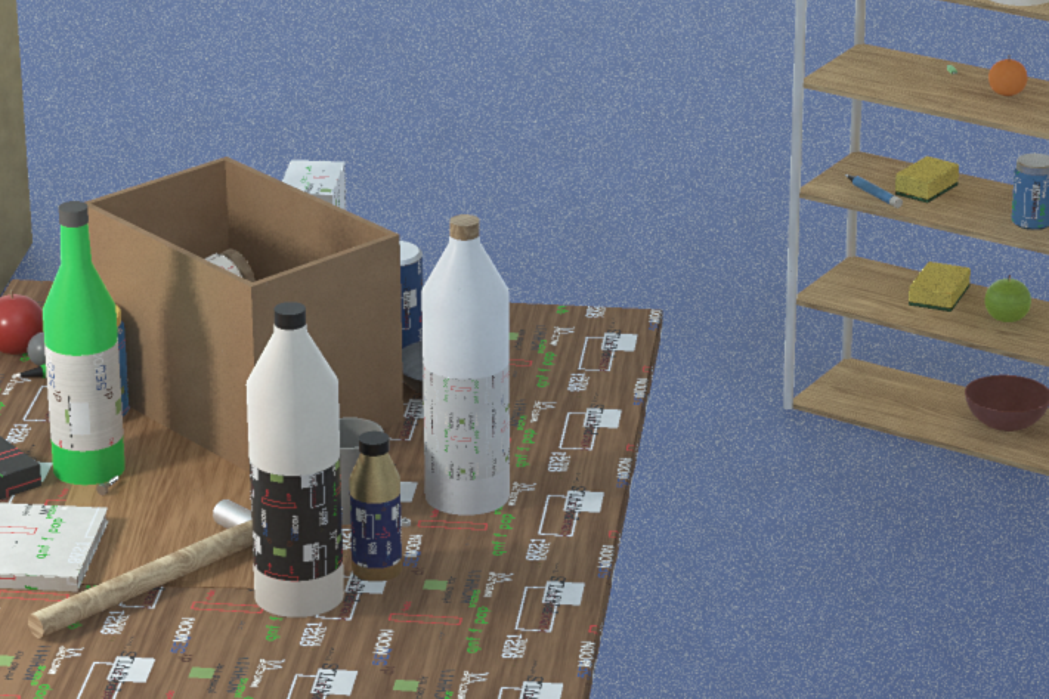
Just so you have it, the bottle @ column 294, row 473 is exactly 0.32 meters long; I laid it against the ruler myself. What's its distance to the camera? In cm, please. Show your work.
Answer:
Real size = 32.0 cm (as stated)
Opposite edges: (288, 302), (301, 616)
Apparent size = sqrt((301 - 288)^2 + (616 - 302)^2) = 314 px
Focal length: about 3520 px
Depth = focal length * real size / apparent size = 3520 * 32.0 / 314 = 358.7 cm
